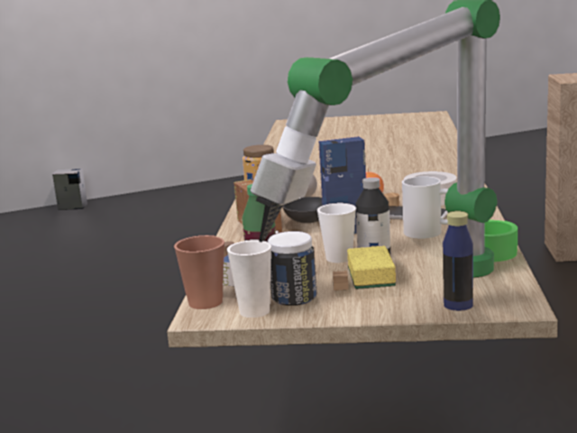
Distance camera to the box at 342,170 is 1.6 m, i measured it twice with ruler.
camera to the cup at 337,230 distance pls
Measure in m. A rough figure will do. 1.5 m
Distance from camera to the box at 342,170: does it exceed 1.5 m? Yes
